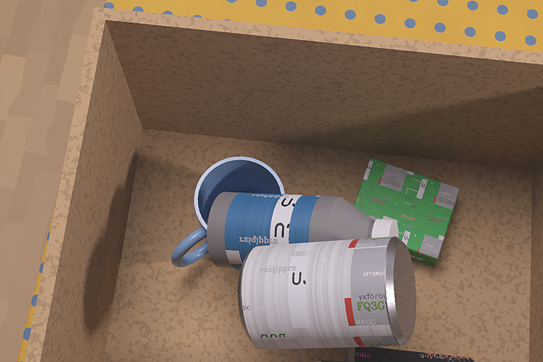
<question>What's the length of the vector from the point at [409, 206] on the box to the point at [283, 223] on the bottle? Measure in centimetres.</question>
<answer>19.2</answer>
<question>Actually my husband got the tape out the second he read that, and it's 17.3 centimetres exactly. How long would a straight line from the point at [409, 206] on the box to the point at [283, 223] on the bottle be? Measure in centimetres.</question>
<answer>17.3</answer>
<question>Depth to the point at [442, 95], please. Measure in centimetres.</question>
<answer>65.6</answer>
